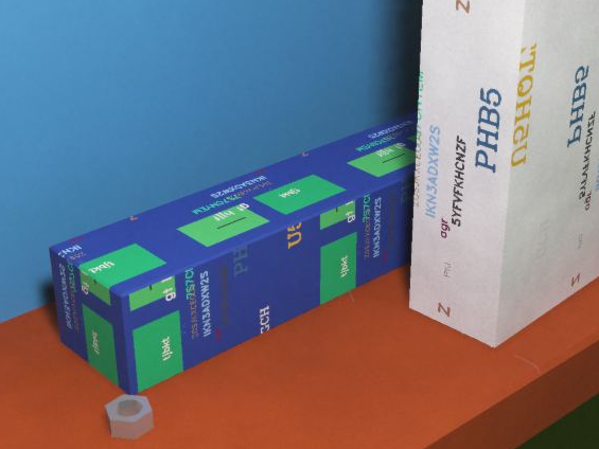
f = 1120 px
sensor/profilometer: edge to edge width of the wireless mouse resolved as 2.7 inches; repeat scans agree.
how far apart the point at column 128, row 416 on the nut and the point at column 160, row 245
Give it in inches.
2.3 inches
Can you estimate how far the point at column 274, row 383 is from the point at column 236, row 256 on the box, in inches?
1.7 inches
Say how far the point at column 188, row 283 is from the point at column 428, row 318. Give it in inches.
3.6 inches
